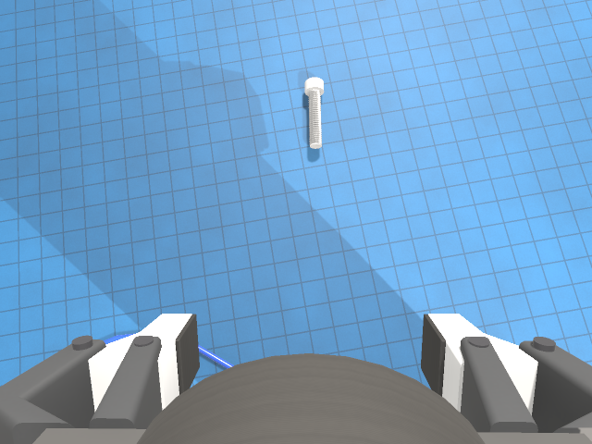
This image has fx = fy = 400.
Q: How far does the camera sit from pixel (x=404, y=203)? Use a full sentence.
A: In camera coordinates, pixel (x=404, y=203) has a depth of 24.7 cm.
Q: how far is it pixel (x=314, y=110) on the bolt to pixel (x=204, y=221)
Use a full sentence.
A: In the real scene, pixel (x=314, y=110) on the bolt and pixel (x=204, y=221) are separated by 9.9 cm, point to point.
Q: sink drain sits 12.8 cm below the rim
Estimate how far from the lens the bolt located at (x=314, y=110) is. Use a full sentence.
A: Seen from the camera, the bolt located at (x=314, y=110) lies at a depth of 25.3 cm.
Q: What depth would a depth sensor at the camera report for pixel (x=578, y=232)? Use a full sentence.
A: The depth of pixel (x=578, y=232) is 24 cm.
